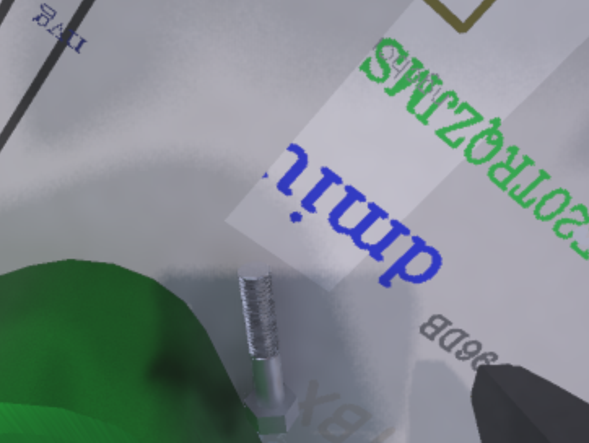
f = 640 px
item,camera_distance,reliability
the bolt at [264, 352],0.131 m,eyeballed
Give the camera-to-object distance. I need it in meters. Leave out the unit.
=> 0.158
